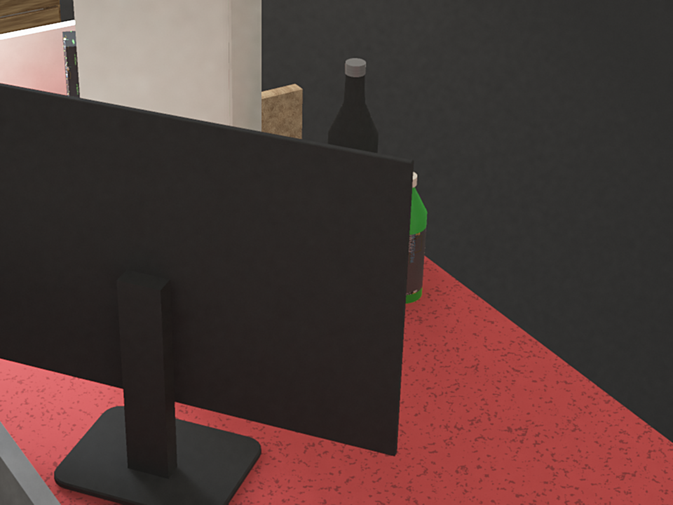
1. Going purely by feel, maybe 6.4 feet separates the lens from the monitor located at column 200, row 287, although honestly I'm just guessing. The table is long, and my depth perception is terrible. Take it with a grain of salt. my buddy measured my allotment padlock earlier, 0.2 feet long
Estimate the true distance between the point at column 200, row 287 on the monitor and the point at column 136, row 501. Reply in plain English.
roughly 0.9 feet
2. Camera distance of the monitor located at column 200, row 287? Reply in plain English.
It's about 5.5 feet away.
